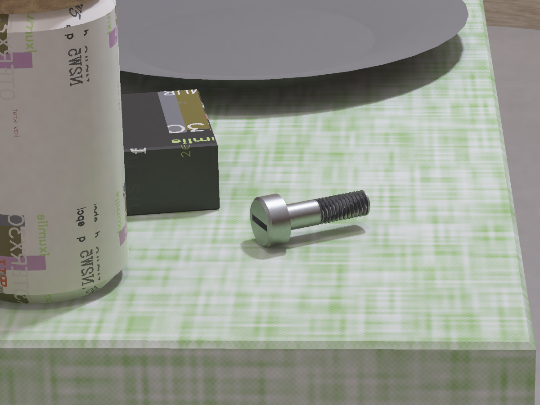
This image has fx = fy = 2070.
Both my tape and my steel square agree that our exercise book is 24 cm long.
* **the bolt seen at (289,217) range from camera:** 75 cm.
